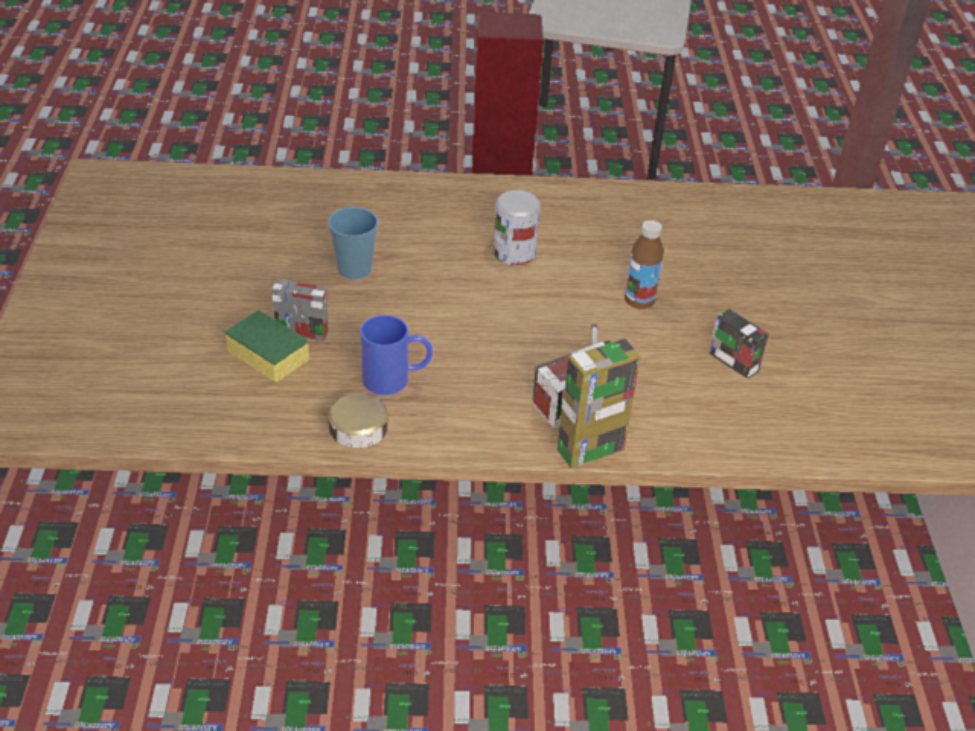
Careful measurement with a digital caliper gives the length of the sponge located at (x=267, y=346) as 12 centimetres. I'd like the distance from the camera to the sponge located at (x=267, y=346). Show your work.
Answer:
Actual span = 12.0 cm (as stated)
Edges: (235, 324), (299, 366)
Apparent span = sqrt((299 - 235)**2 + (366 - 324)**2) = 77 px
Focal length ~ 1220 px
Depth = focal length * actual span / apparent span = 1220 * 12.0 / 77 = 190.1 cm
